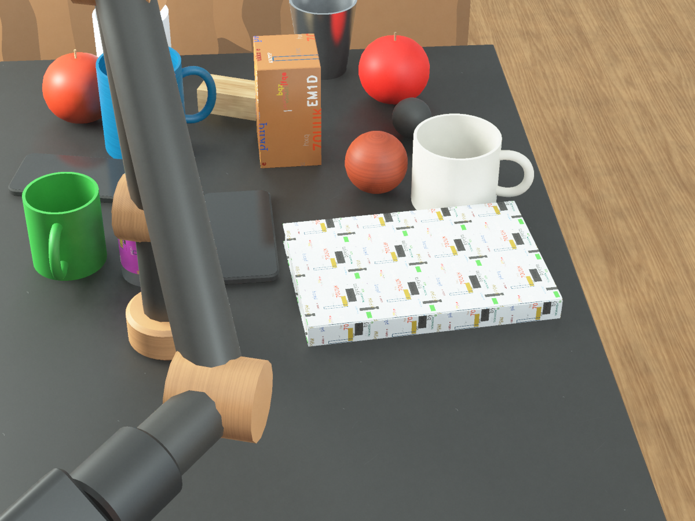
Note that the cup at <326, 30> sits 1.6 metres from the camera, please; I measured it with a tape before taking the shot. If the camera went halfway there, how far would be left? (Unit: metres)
0.8 metres

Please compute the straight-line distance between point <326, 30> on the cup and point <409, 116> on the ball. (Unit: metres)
0.171 metres

